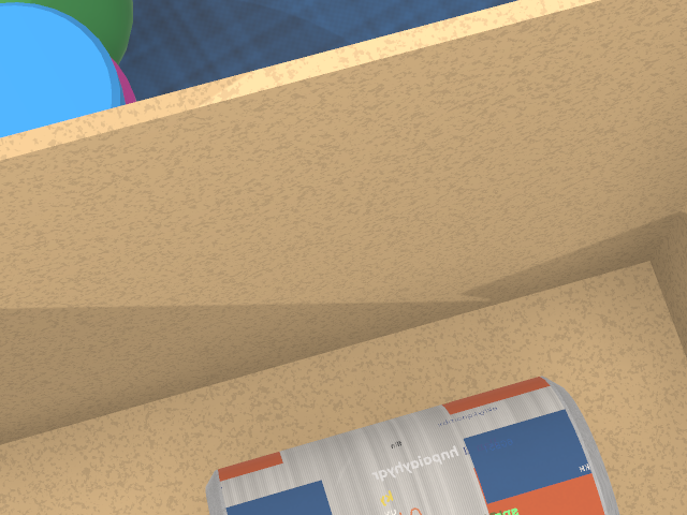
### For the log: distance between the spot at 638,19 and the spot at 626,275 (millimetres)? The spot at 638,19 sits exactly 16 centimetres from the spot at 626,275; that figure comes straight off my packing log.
160 mm

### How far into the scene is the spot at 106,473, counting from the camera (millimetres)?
Around 379 mm

